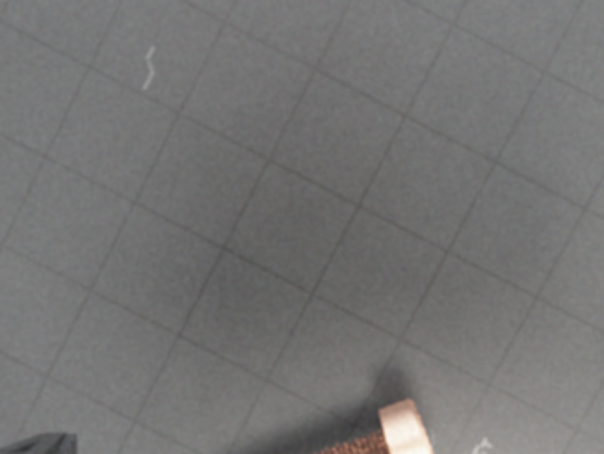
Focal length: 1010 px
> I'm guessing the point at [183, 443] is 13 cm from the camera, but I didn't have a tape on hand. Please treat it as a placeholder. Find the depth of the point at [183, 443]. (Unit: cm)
16.7 cm
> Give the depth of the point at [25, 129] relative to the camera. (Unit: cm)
16 cm
